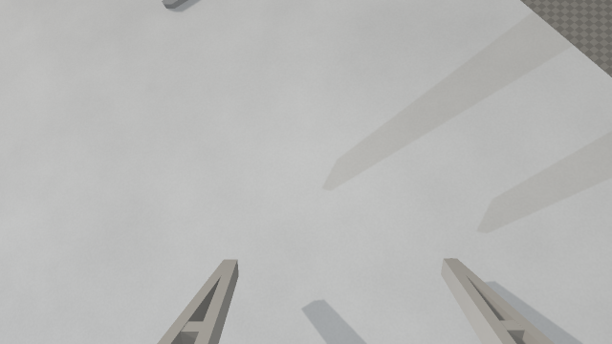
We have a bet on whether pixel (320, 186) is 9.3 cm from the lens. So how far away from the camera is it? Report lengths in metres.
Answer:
0.126 m
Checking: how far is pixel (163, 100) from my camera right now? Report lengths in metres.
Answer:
0.146 m
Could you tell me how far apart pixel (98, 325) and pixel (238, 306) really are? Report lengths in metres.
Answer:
0.053 m
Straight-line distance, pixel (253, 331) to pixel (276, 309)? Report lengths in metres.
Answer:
0.011 m
